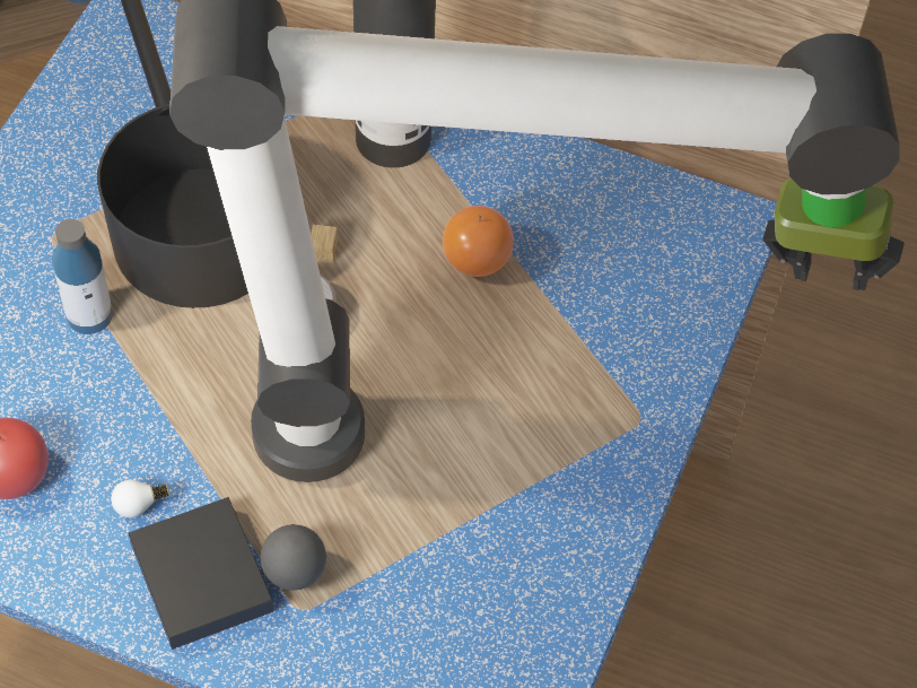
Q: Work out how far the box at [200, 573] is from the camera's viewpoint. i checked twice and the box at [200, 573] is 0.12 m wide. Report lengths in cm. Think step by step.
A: Real span: about 12.0 cm (from the question)
Opposite edges: (149, 591), (252, 552)
Span in the image = sqrt((252 - 149)^2 + (591 - 552)^2) = 110 px
Focal length: about 1900 px
Depth = focal length * real span / span in the image = 1900 * 12.0 / 110 = 207.3 cm
